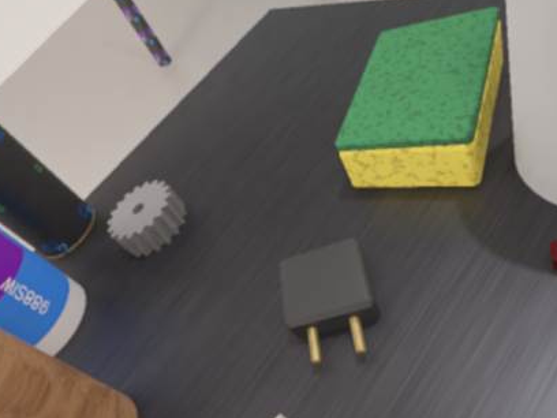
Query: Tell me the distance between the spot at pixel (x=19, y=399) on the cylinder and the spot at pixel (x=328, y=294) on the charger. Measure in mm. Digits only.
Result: 128
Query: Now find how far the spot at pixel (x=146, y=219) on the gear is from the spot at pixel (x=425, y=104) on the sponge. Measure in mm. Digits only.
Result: 176
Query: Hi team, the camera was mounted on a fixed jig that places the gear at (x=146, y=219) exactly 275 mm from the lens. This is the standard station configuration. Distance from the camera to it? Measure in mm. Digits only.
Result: 275
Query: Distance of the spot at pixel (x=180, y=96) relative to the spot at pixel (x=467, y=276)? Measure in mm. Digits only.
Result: 2102
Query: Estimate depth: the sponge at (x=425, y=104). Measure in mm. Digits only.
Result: 214
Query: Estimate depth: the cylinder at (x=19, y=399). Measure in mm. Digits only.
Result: 151
